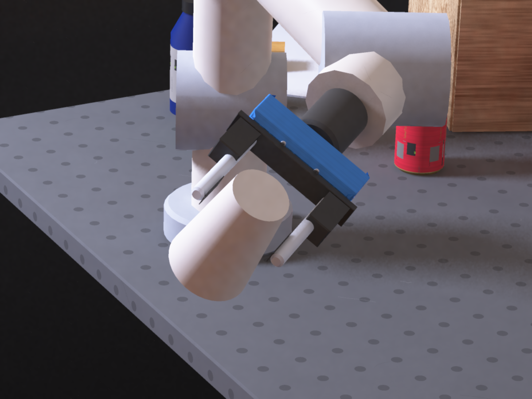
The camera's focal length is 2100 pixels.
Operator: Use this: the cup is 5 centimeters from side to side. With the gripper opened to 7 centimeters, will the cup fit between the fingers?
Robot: Yes
